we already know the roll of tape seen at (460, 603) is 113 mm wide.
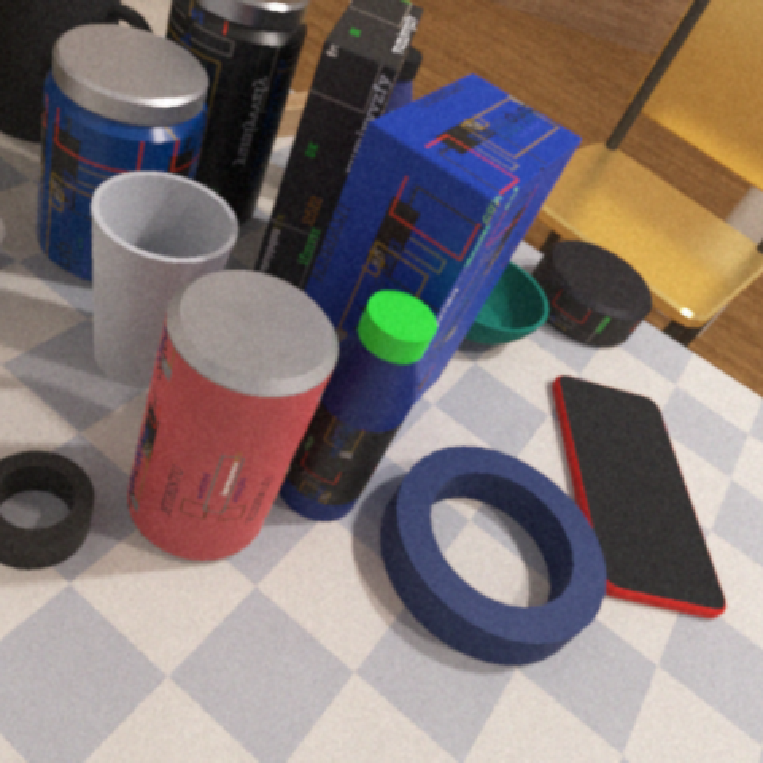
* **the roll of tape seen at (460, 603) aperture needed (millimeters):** 113
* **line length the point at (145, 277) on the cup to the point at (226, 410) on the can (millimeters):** 107
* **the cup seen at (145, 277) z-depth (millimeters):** 373
